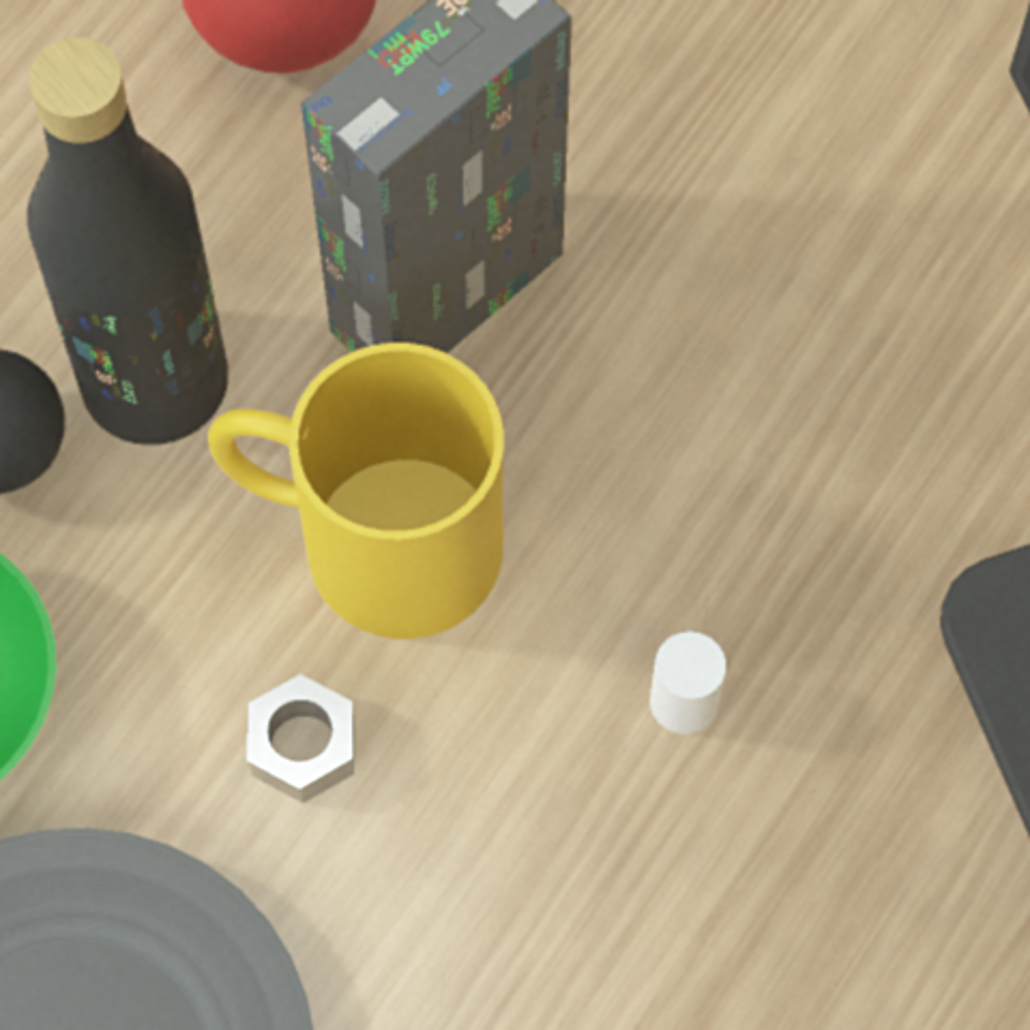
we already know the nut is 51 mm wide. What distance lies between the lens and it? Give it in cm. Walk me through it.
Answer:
True span ~ 5.1 cm (as stated)
Edges: (249, 739), (352, 739)
Apparent span = 352 - 249 = 103 px
Focal length ~ 2930 px
Distance = focal length * true span / apparent span = 2930 * 5.1 / 103 = 145.1 cm
